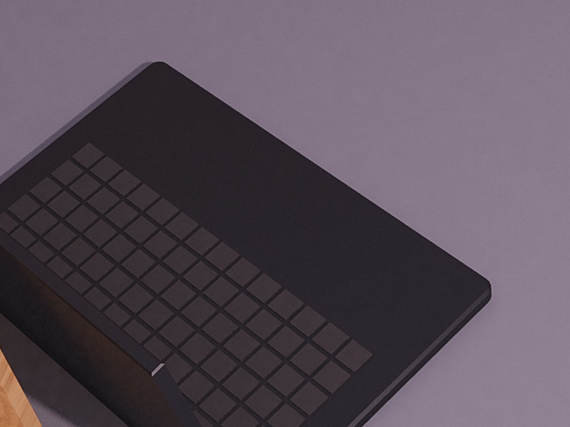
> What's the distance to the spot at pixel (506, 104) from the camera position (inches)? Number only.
38
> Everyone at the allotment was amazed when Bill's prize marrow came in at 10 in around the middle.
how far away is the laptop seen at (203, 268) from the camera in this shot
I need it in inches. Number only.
36
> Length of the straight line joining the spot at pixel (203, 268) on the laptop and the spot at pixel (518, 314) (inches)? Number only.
8
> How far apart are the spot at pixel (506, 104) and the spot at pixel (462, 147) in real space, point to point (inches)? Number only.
2
